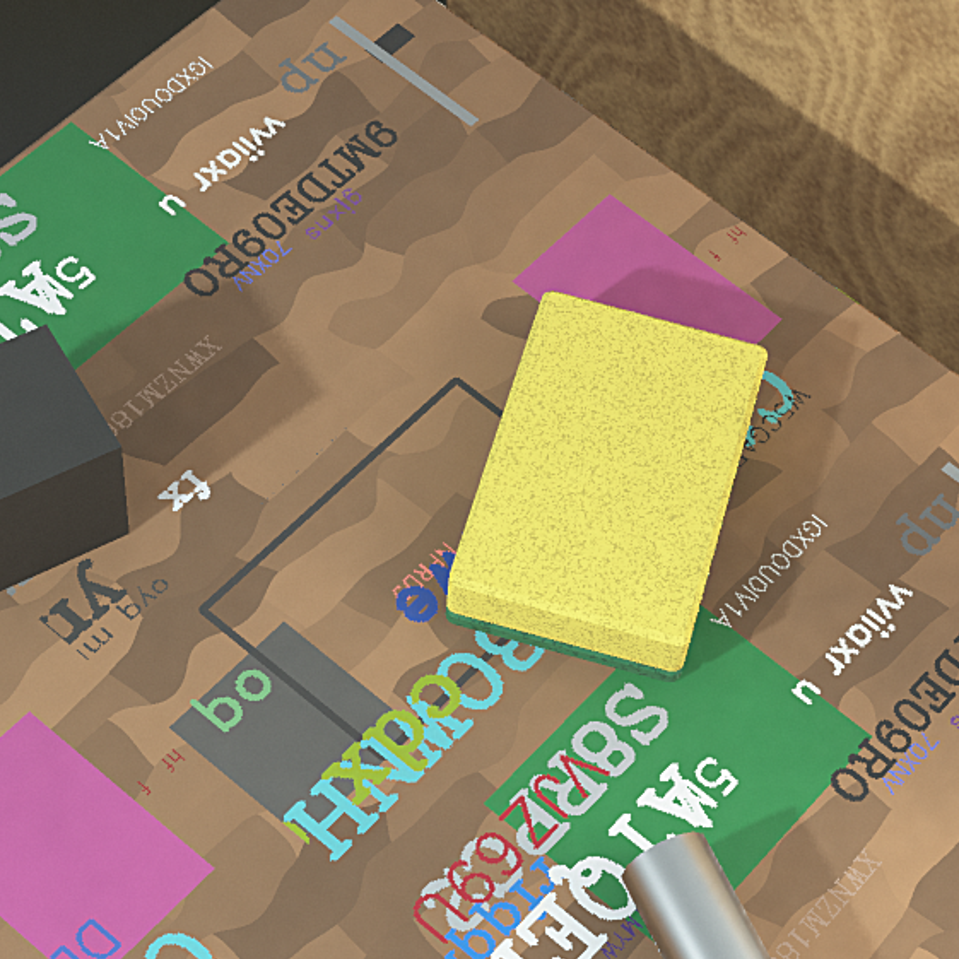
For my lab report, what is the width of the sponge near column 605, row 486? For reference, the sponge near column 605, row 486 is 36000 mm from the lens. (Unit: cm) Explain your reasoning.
36000 mm can't be right, so I'll go by the picture.
Depth ≈ 85.1 cm
Edge pixels: (490, 453), (724, 517)
Span in the image = √((724 − 490)² + (517 − 453)²) = 243 px
Focal length ≈ 2820 px
True span = depth × span in the image ÷ focal length = 85.1 × 243 ÷ 2820 = 7.3 cm
